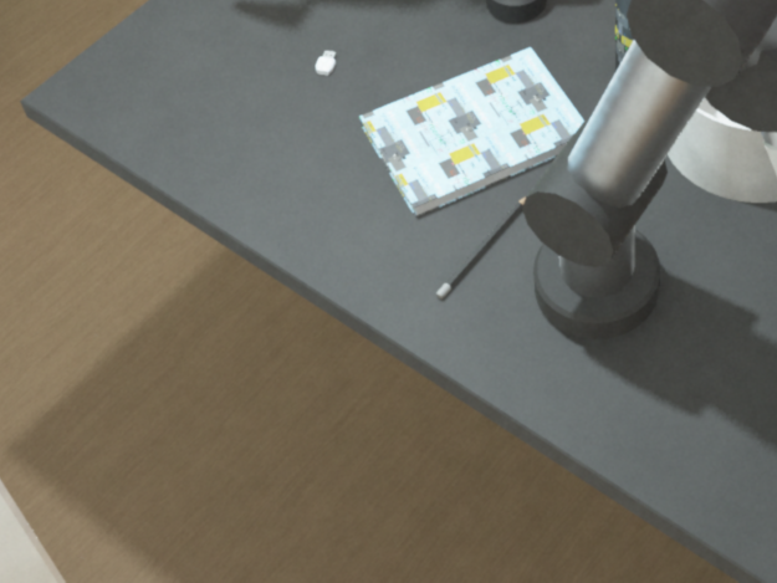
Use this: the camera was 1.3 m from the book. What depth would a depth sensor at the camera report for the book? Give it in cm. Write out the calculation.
Depth ≈ 130.0 cm (as stated)
Answer: 130.0 cm
